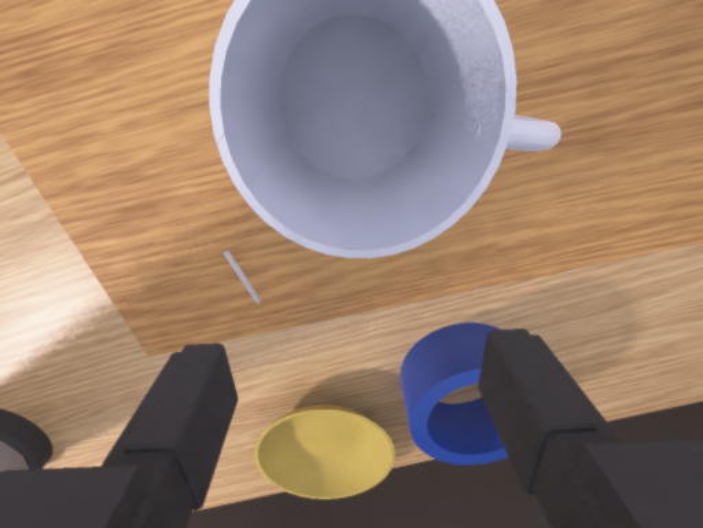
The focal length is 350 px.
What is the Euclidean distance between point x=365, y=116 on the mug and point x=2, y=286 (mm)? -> 278 mm
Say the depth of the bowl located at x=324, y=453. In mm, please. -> 331 mm
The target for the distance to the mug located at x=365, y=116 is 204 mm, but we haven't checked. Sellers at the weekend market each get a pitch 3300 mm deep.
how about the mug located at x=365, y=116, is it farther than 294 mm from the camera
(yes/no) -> no
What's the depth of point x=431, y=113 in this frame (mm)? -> 185 mm
